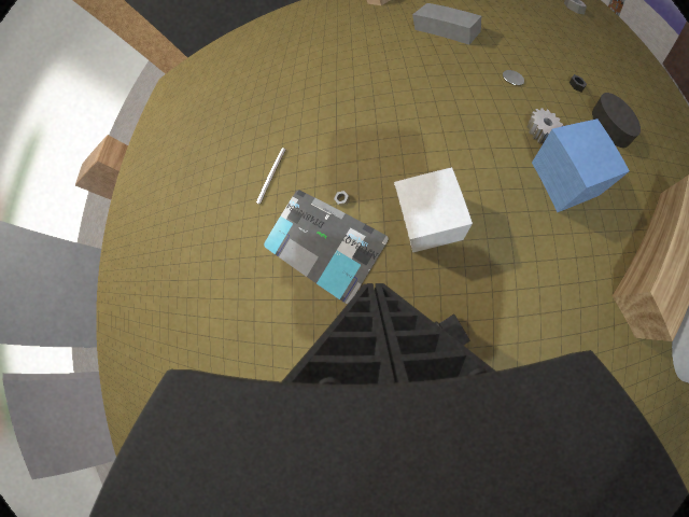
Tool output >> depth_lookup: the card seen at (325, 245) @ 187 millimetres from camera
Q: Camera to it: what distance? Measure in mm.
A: 187mm.
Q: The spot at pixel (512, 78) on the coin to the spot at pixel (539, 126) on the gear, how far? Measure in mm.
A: 70mm.
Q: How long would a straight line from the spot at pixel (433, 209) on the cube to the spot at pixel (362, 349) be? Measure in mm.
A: 86mm.
